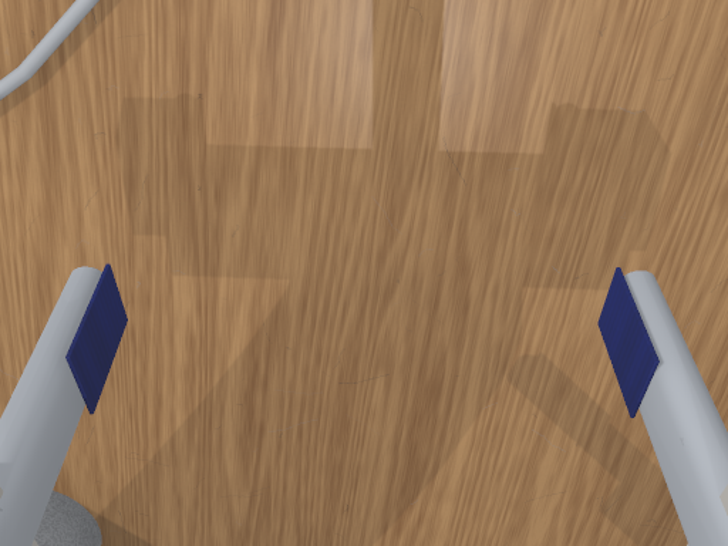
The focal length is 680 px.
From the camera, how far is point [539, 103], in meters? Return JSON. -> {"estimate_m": 0.203}
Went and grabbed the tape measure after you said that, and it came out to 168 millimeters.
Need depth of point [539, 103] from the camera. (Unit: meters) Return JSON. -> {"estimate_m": 0.168}
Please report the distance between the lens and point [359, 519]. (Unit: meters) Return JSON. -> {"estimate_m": 0.236}
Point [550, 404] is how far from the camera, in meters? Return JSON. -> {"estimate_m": 0.209}
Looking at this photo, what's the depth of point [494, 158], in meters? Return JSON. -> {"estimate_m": 0.175}
